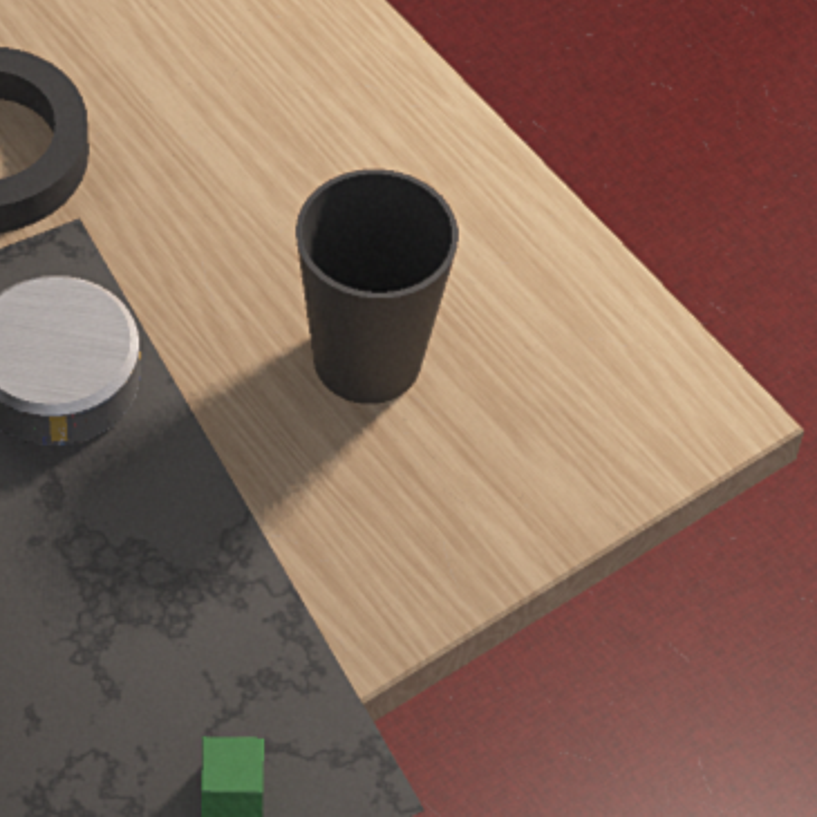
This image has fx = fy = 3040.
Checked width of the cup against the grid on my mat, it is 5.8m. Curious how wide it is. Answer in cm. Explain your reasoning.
5.8m can't be right, so I'll go by the picture.
Depth ≈ 144.9 cm
Edge pixels: (300, 264), (439, 305)
Apparent size = √((439 - 300)² + (305 - 264)²) = 145 px
True size = depth · apparent size / focal length = 144.9 · 145 / 3040 = 6.9 cm
